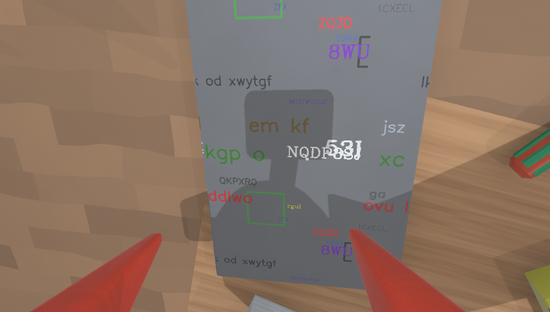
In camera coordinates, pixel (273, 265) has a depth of 23.5 cm.
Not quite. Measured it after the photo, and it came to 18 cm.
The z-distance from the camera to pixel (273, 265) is 18 cm.
